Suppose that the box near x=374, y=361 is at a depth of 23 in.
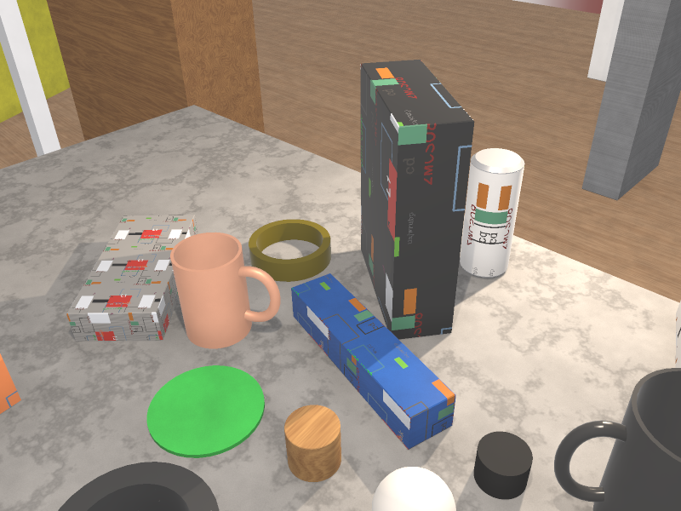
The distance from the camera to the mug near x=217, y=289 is 25 in.
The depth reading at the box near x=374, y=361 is 23 in.
